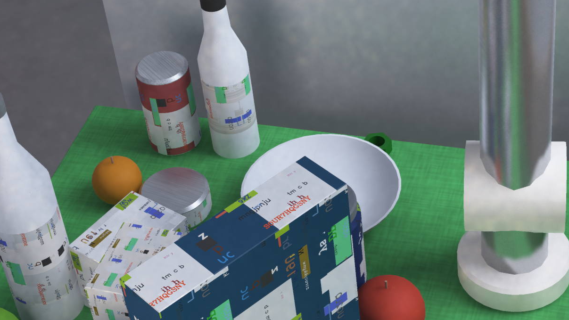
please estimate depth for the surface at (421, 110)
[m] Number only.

1.83

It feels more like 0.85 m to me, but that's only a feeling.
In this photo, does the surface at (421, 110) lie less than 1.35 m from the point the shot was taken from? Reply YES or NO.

NO

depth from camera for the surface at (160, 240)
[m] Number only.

1.4

